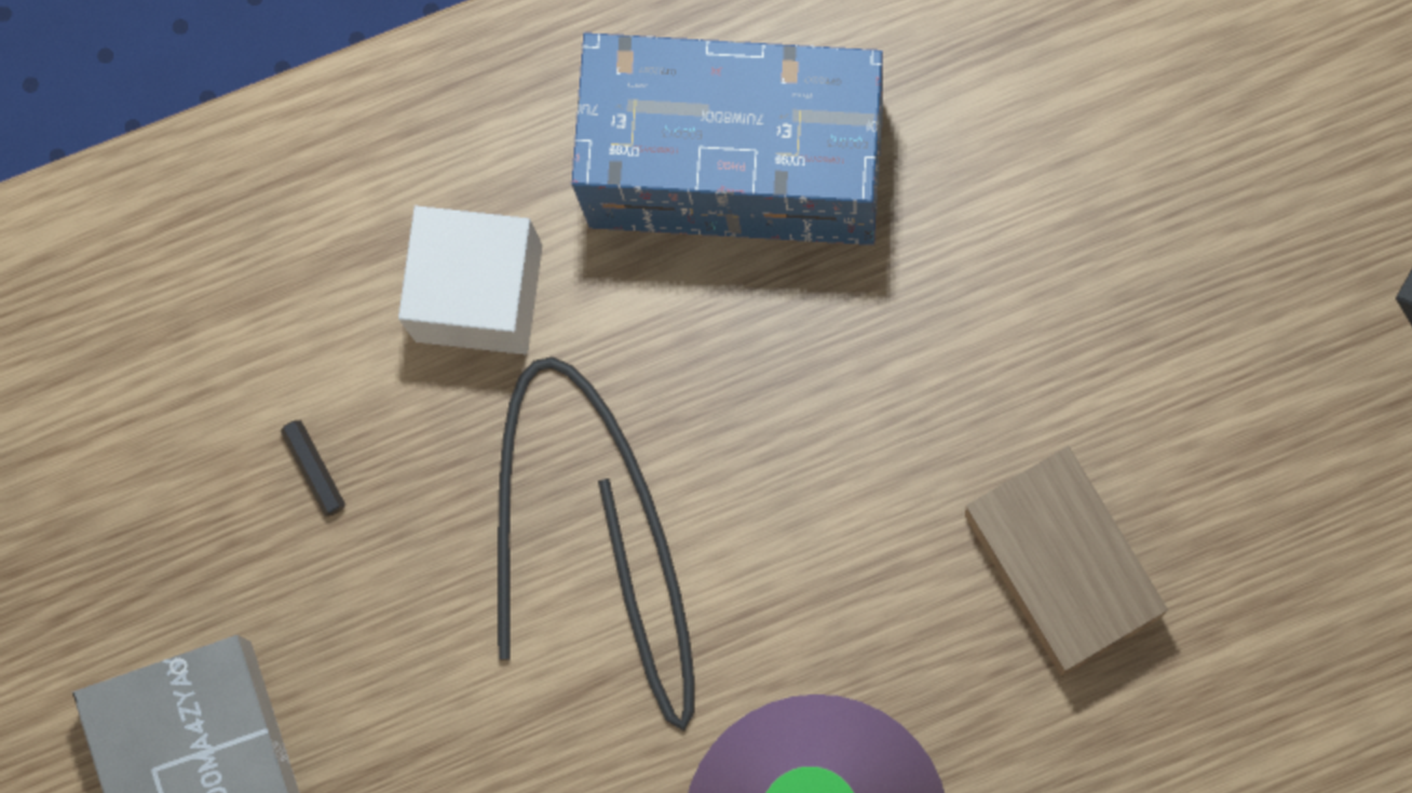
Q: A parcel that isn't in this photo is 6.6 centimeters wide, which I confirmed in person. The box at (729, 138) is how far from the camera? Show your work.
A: True size ≈ 12.0 cm
Edges: (576, 129), (879, 147)
Size in pixels = √((879 - 576)² + (147 - 129)²) = 304 px
Focal length ≈ 3070 px
Distance from the camera = focal length · true size / size in pixels = 3070 · 12.0 / 304 = 121.2 cm
